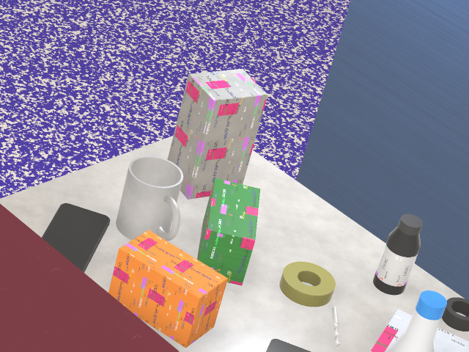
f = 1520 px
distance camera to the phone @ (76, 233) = 199 cm.
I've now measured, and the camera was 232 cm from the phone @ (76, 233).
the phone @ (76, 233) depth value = 232 cm.
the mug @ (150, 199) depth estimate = 230 cm.
